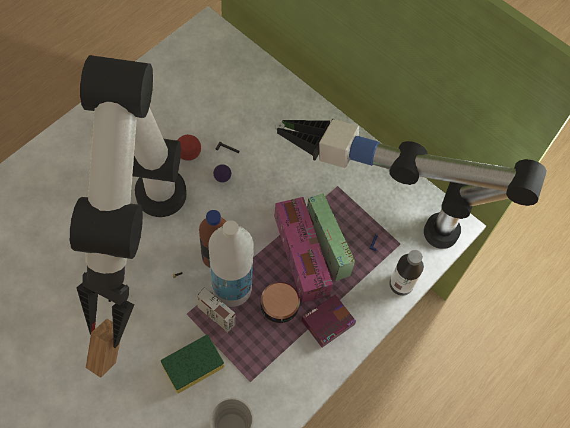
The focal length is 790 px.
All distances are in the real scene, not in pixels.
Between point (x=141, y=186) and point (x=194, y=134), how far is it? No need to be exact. 0.2 m
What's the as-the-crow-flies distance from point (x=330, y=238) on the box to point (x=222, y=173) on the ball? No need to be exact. 0.3 m
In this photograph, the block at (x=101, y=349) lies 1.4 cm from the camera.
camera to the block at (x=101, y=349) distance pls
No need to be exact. About 1.4 m, going by the photo. Is 1.4 cm a typo?
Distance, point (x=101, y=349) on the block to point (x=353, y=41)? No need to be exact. 0.9 m
